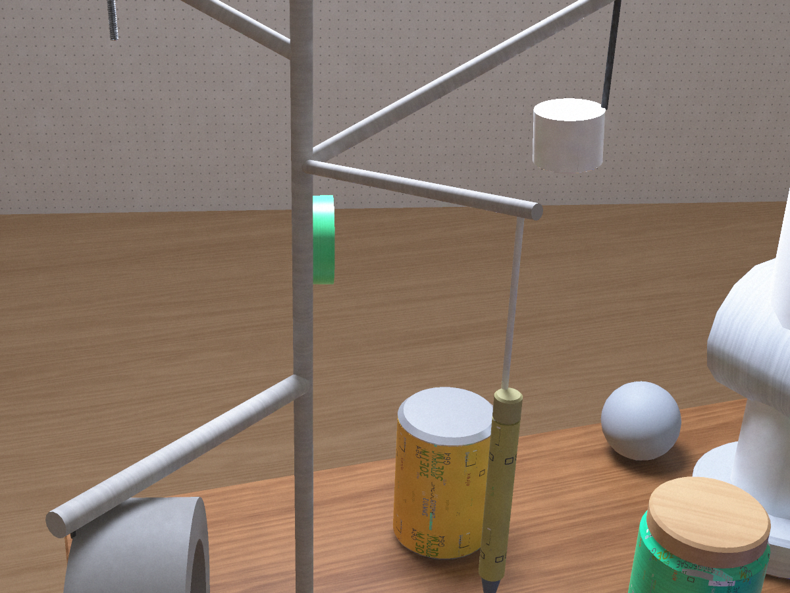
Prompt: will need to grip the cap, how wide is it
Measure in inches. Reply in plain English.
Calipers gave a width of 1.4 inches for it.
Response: It's 1.4 inches, as stated.

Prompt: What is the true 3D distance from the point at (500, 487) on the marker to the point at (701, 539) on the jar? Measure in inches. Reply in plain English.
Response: 7.8 inches

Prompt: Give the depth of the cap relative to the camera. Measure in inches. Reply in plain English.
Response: Depth: 21.7 inches.

